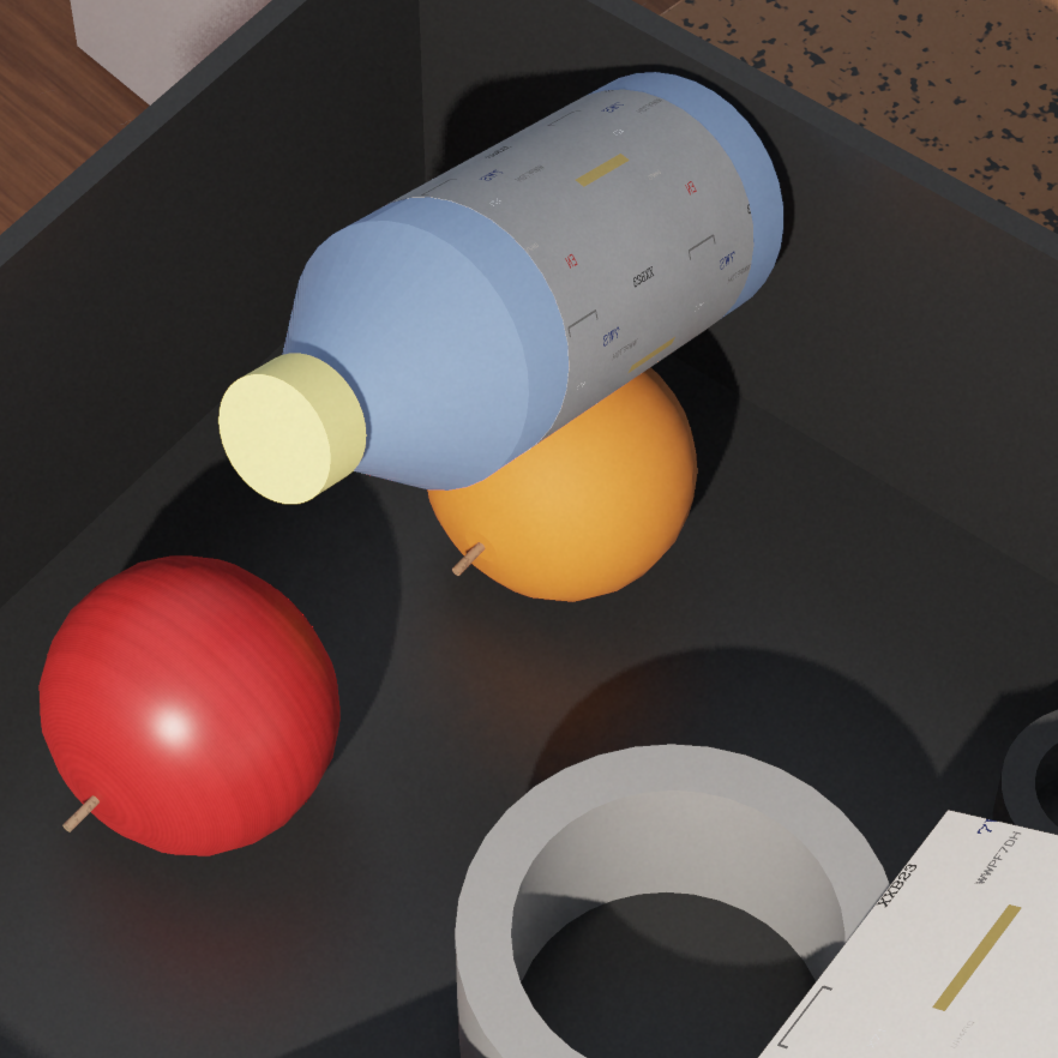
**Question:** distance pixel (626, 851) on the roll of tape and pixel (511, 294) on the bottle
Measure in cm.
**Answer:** ~14.8 cm.

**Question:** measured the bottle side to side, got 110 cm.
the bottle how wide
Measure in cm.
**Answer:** 110 cm can't be right. It looks like about 6.3 cm.

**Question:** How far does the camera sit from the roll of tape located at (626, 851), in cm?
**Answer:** ~78.4 cm.

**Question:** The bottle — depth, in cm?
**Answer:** ~71.8 cm.

